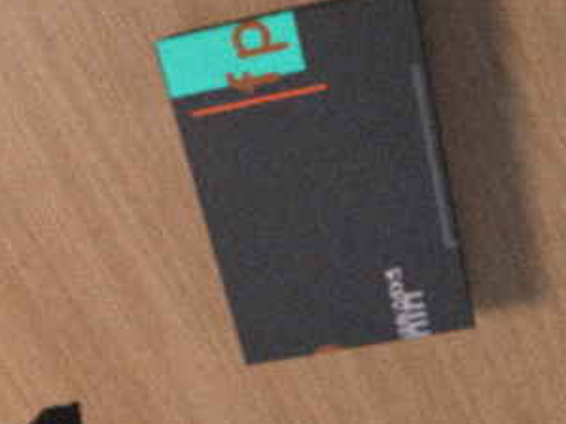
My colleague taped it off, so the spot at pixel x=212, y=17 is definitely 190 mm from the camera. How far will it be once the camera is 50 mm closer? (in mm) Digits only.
140
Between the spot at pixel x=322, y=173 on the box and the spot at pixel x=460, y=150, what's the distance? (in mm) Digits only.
37
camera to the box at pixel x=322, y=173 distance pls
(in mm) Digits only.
180
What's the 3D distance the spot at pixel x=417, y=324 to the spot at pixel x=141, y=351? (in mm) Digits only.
78
